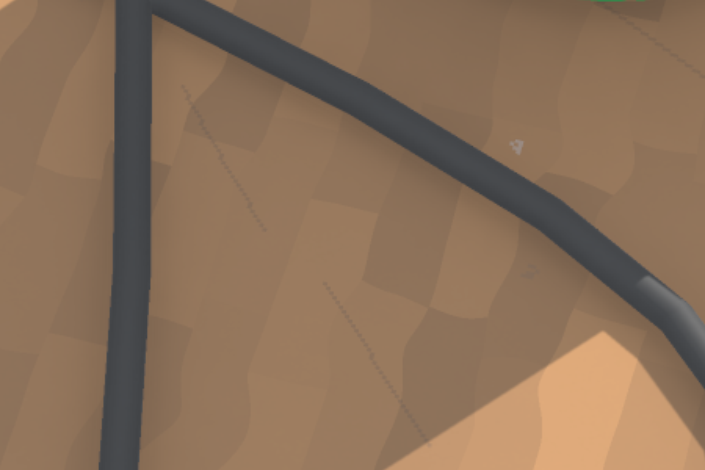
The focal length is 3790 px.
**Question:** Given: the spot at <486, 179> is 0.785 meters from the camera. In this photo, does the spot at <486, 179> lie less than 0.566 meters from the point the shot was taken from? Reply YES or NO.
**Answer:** NO.

